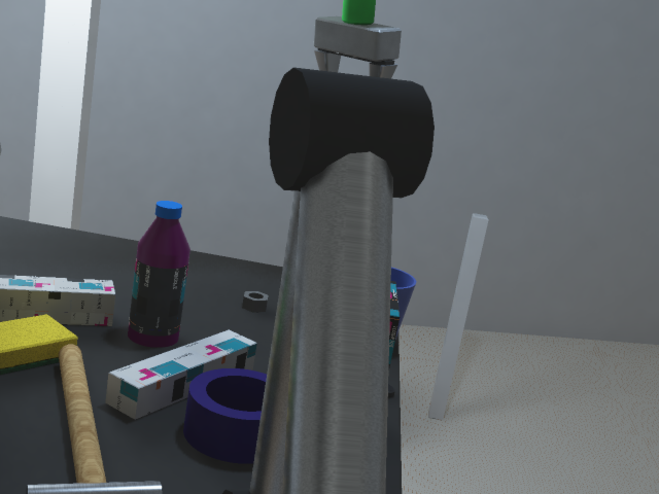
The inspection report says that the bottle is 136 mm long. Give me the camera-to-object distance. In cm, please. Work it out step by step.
Real span ≈ 13.6 cm (given)
Edge pixels: (151, 346), (169, 201)
Span in pixels = √((169 − 151)² + (346 − 201)²) = 146 px
Focal length ≈ 980 px
Distance = focal length × real span / span in pixels = 980 × 13.6 / 146 = 91.3 cm
